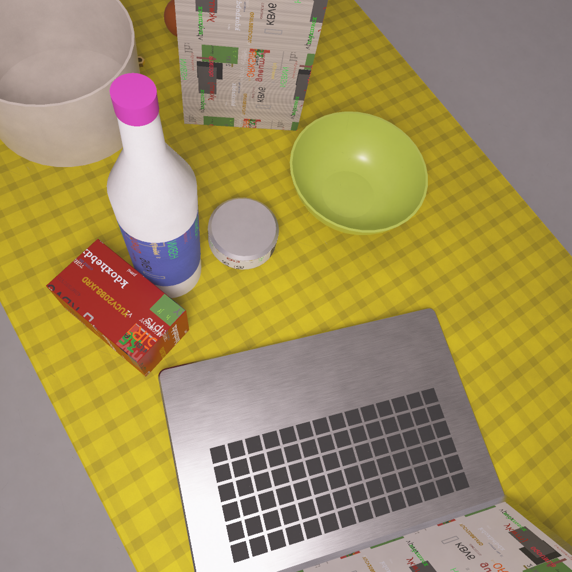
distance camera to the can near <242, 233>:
60 centimetres
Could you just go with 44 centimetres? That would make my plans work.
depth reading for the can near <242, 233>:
60 centimetres
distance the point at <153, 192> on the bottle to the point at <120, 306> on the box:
16 centimetres
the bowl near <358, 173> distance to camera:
69 centimetres
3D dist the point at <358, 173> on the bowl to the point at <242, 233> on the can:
20 centimetres
